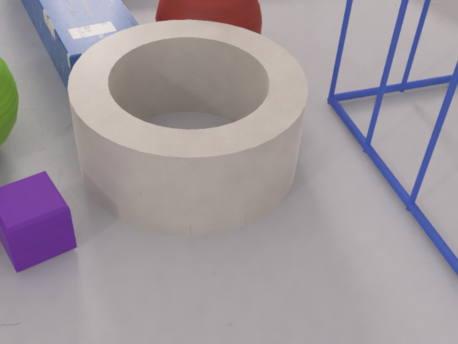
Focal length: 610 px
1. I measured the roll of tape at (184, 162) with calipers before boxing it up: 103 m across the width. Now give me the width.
It looks closer to 103 millimetres, so I'd double-check that 103 m.
